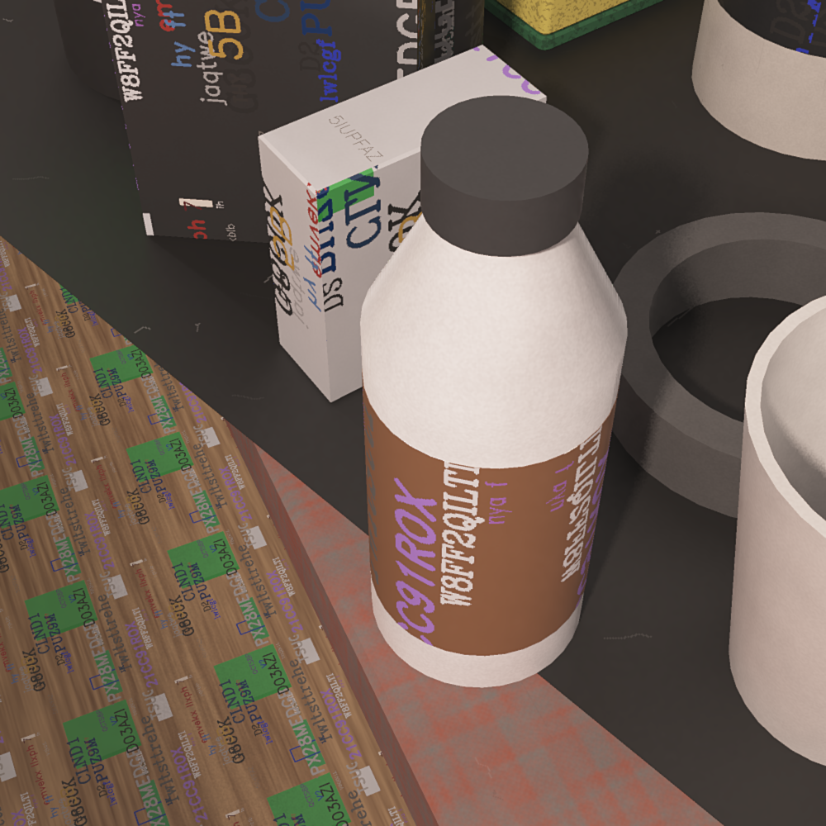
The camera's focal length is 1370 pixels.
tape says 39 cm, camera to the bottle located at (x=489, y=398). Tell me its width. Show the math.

Depth = 39.0 cm (given)
Edge pixels: (362, 370), (614, 411)
Size in the image = √((614 − 362)² + (411 − 370)²) = 255 px
True size = depth × size in the image / focal length = 39.0 × 255 / 1370 = 7.3 cm
